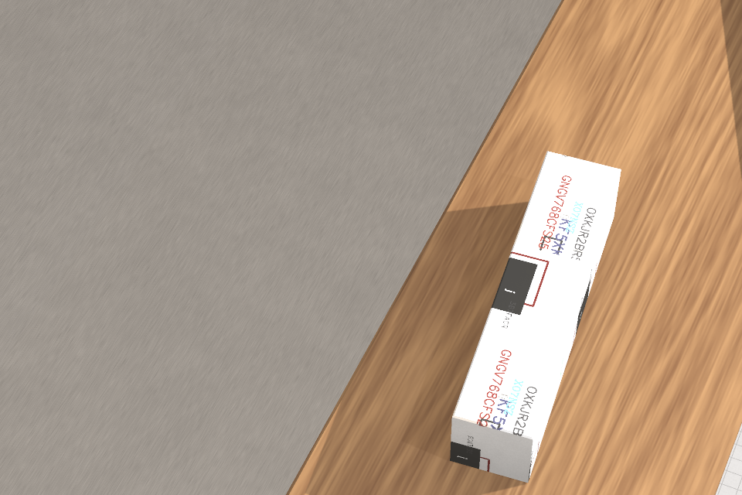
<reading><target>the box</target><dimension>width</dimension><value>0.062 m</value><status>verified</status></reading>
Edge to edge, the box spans 0.062 m.
